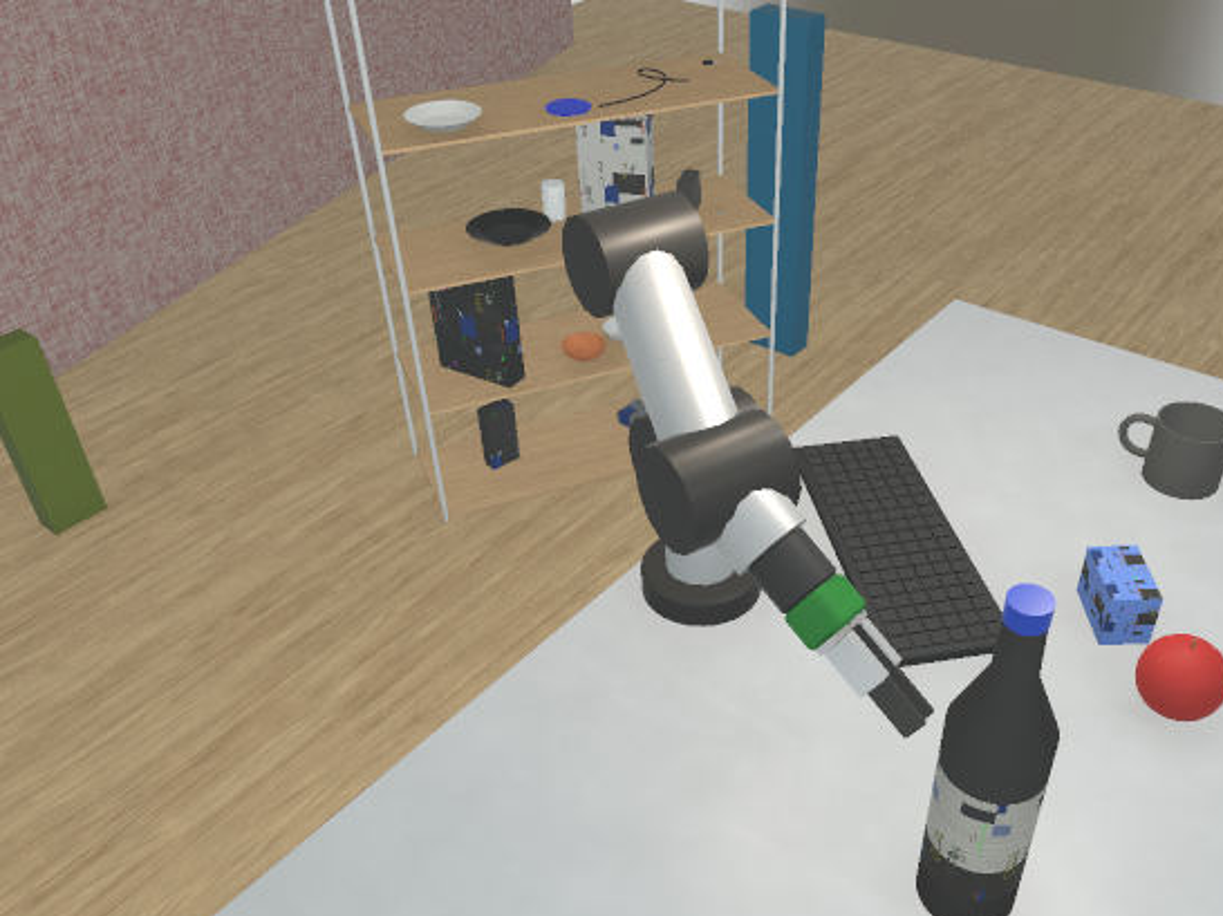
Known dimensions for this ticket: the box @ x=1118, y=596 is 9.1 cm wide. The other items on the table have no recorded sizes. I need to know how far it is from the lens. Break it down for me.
Real size ~ 9.1 cm (as stated)
Opposite edges: (1080, 595), (1161, 595)
Size in pixels = 1161 - 1080 = 81 px
Focal length ~ 1160 px
Distance from the camera = focal length * real size / size in pixels = 1160 * 9.1 / 81 = 130.3 cm
